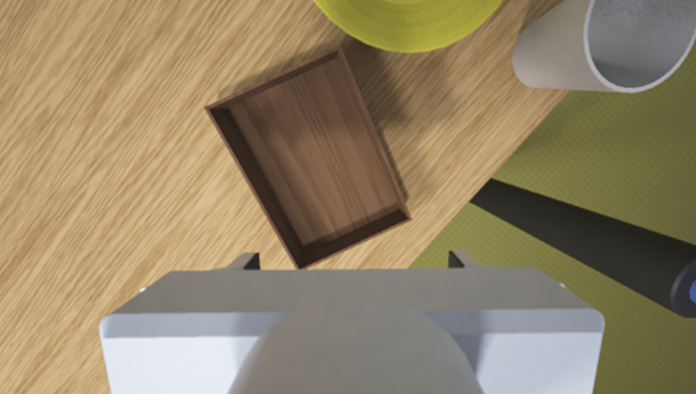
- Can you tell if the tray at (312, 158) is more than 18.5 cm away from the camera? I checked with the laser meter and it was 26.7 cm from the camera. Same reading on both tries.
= yes
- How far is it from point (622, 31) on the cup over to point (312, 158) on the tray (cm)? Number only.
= 26.1
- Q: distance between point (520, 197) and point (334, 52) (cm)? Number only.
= 53.7
